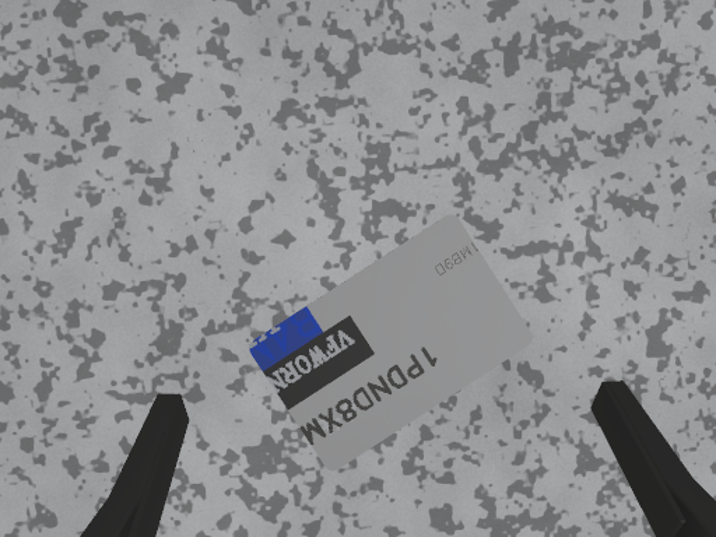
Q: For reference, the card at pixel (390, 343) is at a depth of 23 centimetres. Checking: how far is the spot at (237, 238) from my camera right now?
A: 22.8 centimetres
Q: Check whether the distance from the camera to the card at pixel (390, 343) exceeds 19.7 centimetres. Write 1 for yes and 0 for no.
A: 1
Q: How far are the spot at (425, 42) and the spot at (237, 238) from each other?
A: 12.8 centimetres
